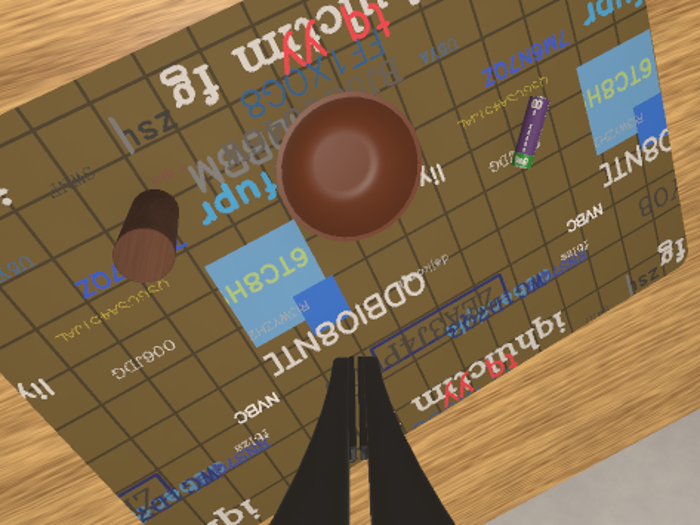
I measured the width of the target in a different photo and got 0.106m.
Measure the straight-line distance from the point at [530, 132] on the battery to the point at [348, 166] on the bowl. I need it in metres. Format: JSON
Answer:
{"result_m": 0.133}
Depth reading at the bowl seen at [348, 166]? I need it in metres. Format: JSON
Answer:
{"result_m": 0.34}
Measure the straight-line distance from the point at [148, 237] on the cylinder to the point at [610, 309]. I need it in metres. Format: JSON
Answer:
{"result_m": 0.395}
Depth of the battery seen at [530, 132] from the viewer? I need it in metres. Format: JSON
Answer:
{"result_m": 0.359}
